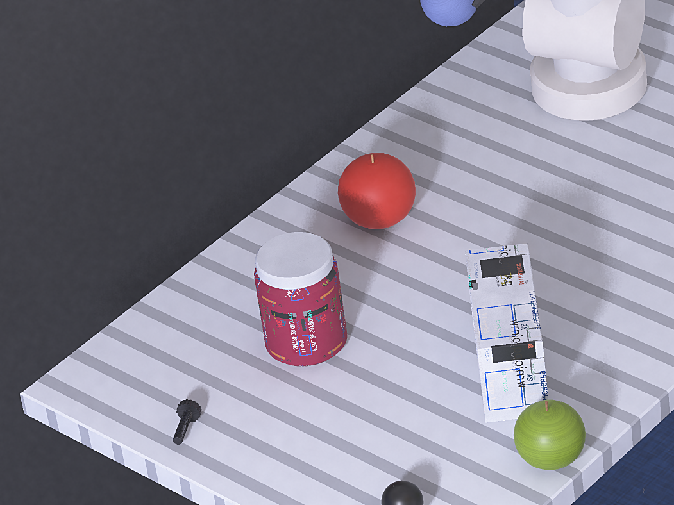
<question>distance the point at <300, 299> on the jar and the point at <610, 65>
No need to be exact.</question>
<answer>0.5 m</answer>
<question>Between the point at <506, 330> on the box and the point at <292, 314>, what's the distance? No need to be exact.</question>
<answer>0.2 m</answer>
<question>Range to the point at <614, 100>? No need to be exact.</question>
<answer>3.6 m</answer>
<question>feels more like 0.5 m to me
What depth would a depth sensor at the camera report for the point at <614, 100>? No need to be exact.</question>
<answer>3.6 m</answer>
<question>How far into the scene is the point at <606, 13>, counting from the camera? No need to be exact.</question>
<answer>3.5 m</answer>
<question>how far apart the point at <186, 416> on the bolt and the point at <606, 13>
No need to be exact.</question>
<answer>0.7 m</answer>
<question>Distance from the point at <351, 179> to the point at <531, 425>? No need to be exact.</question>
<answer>0.4 m</answer>
